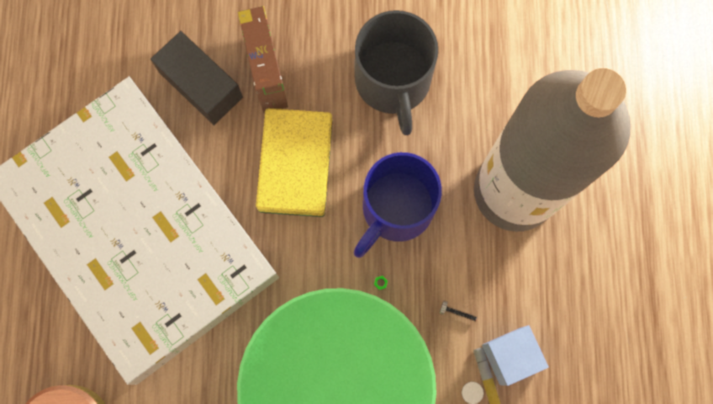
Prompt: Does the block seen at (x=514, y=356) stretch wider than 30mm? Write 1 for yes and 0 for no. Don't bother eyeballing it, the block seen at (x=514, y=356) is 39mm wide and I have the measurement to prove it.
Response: 1

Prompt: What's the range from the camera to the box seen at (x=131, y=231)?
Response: Depth: 657mm.

